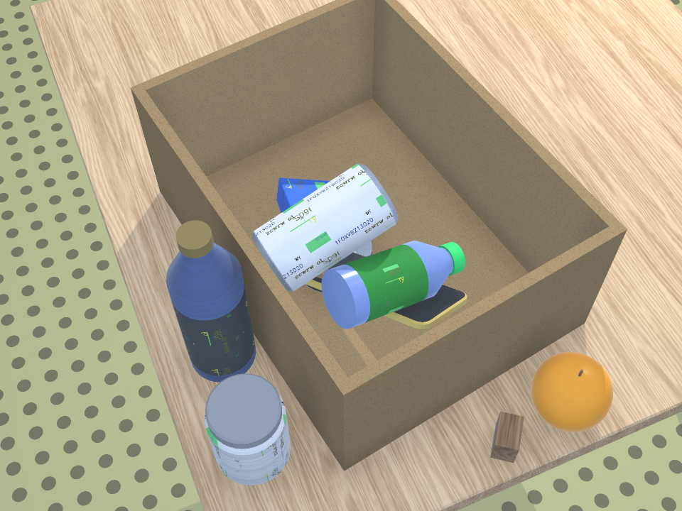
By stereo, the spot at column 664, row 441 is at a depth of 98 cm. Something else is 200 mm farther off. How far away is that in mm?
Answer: 1180 mm
